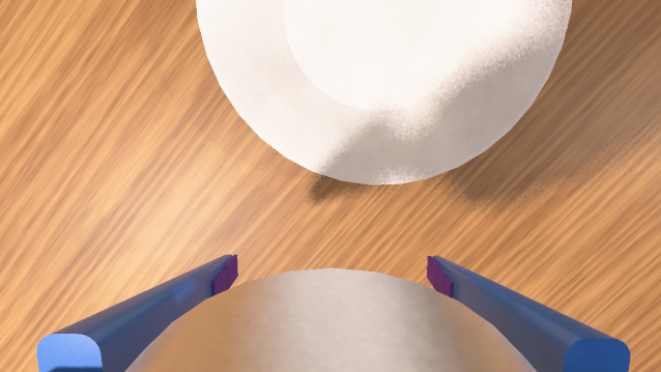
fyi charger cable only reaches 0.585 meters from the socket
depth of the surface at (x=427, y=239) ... 0.193 meters
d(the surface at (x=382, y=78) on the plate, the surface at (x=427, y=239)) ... 0.096 meters
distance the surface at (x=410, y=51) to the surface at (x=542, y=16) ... 0.062 meters
